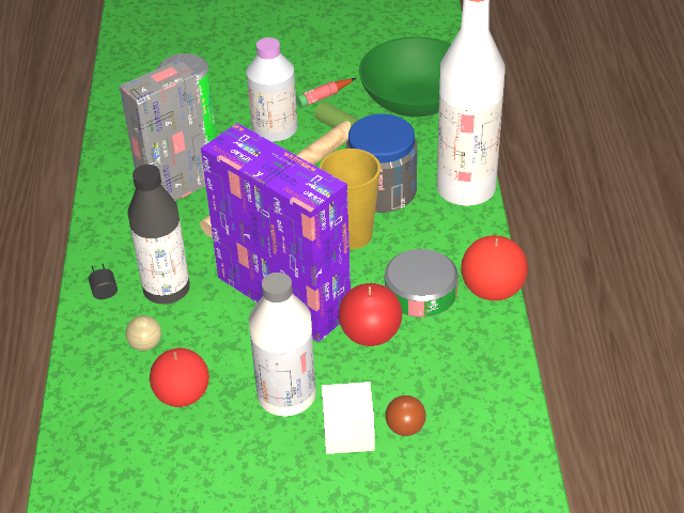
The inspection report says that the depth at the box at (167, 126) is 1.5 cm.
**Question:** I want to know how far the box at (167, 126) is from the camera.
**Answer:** 1.5 cm can't be right. It looks like about 1.52 metres.

